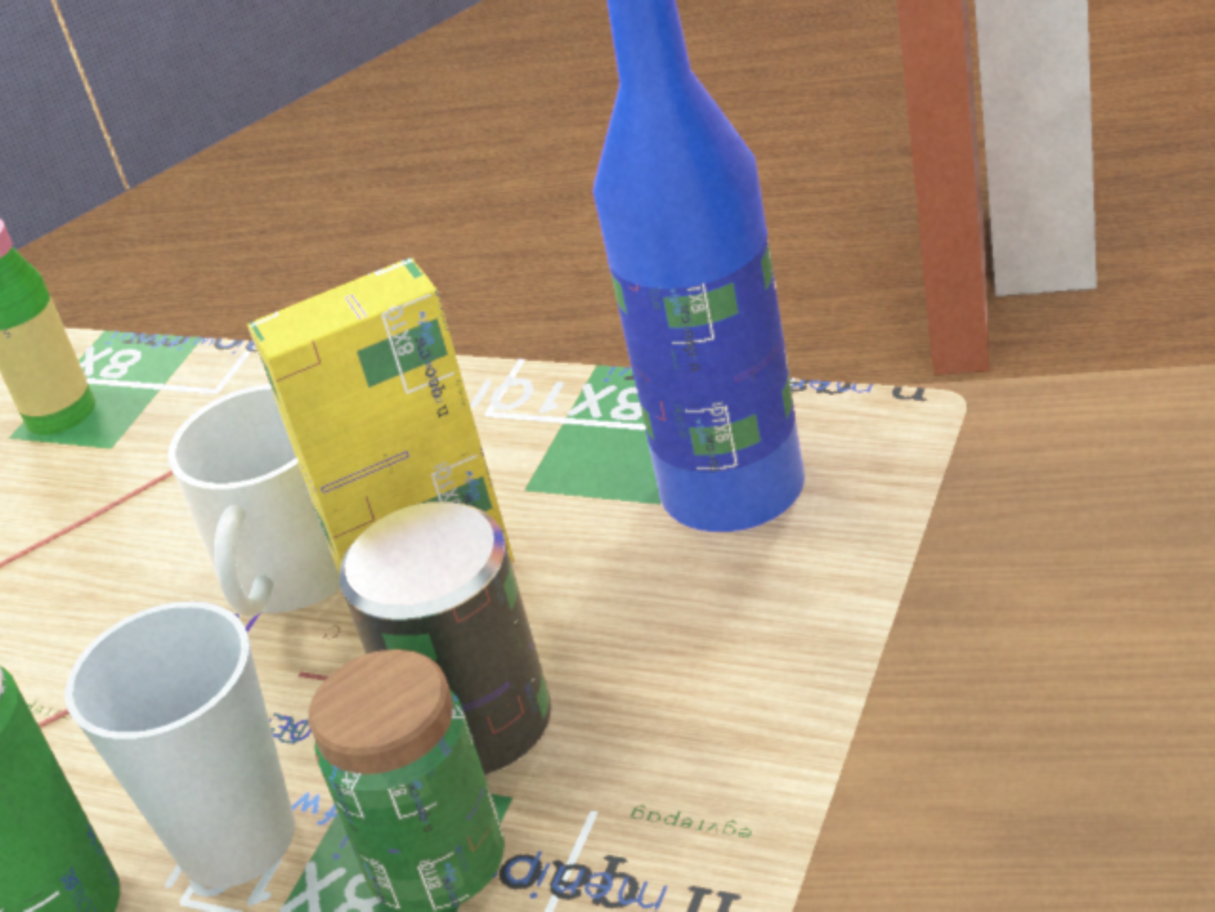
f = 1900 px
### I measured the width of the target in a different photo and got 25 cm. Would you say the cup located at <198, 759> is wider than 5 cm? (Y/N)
Y.

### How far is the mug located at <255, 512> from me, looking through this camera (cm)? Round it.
94 cm.

